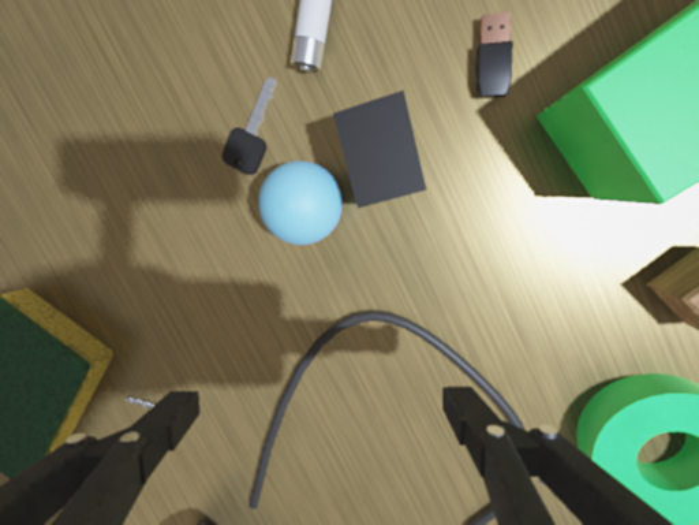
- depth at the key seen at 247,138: 19.7 centimeters
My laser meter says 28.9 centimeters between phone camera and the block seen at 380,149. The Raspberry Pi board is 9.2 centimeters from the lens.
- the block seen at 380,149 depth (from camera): 28.9 centimeters
